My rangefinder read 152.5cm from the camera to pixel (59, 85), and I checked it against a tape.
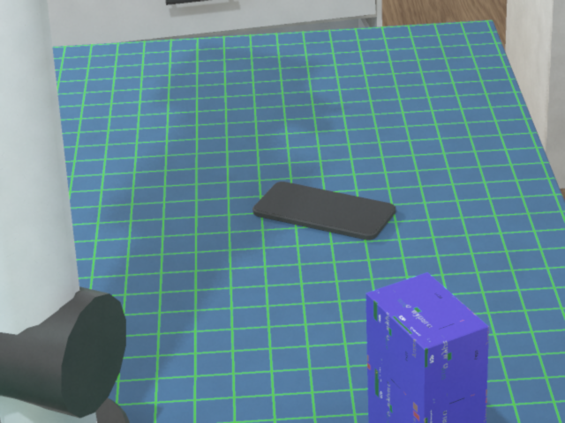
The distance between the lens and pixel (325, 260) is 123.1cm.
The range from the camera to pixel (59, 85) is 152.5cm.
